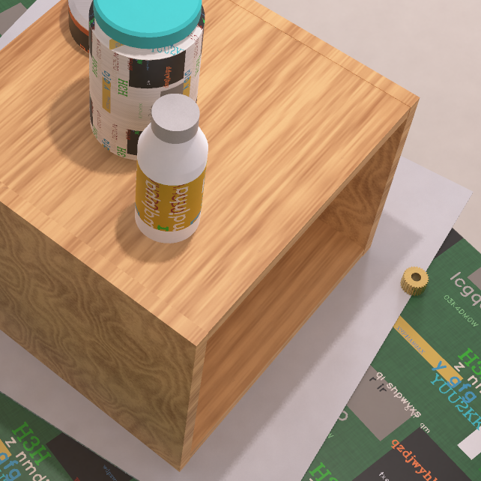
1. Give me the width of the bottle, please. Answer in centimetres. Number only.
4.4
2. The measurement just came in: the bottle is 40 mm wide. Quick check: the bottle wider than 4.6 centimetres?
Nope
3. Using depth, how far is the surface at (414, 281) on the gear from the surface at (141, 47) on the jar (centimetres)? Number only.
36.4
